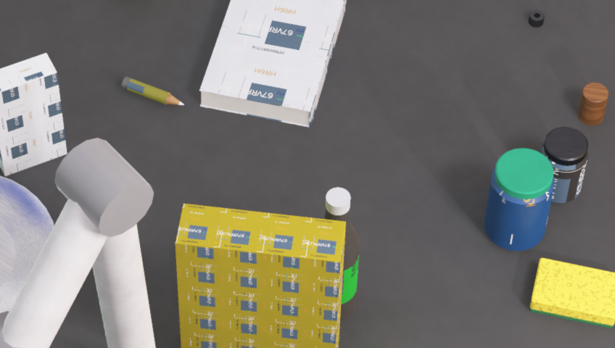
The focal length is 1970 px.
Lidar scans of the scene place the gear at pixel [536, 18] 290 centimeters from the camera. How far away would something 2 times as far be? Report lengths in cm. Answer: 580 cm.
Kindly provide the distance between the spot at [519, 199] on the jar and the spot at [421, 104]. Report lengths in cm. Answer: 30 cm.
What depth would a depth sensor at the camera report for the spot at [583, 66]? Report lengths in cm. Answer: 286 cm.
